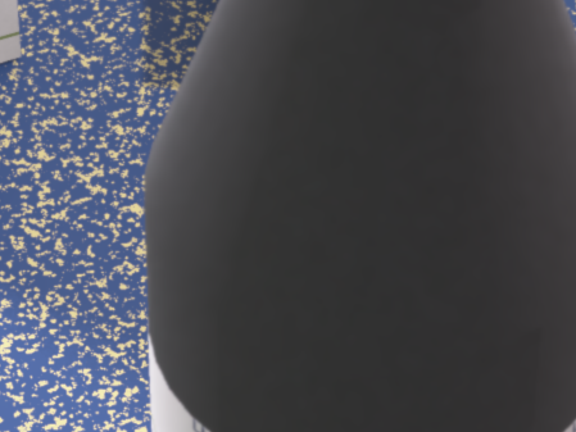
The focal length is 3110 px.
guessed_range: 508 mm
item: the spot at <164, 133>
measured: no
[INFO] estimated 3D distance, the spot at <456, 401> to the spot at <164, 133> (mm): 48
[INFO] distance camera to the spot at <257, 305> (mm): 363
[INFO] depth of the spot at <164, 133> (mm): 378
